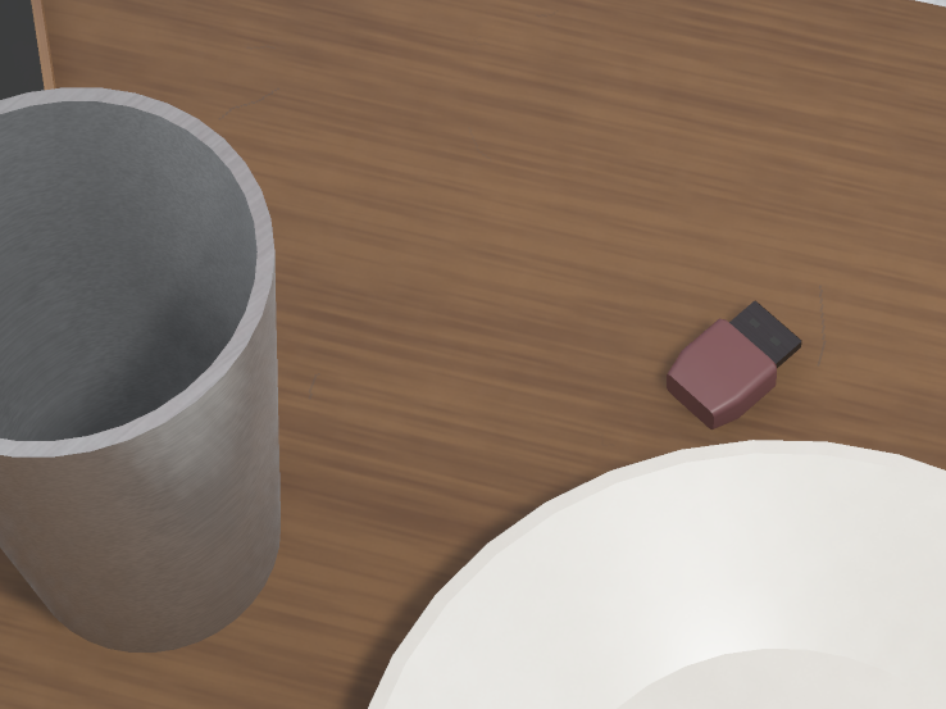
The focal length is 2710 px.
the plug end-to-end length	2.8 centimeters
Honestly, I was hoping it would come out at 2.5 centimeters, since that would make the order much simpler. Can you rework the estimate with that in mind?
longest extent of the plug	2.8 centimeters
